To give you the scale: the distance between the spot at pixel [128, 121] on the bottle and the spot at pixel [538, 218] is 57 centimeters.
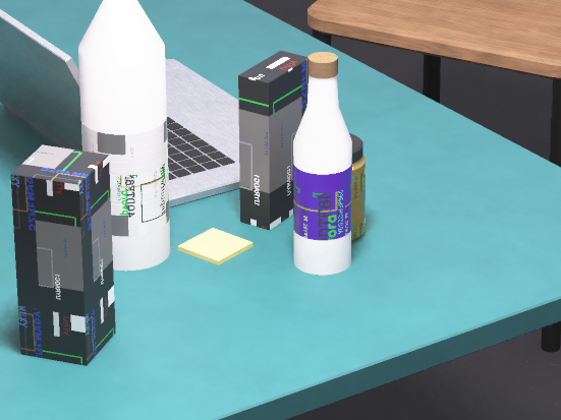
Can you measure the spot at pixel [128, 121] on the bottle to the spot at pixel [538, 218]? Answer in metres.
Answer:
0.57
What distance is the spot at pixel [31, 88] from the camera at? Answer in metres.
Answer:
3.5
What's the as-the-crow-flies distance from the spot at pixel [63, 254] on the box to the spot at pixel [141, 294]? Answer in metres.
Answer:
0.23
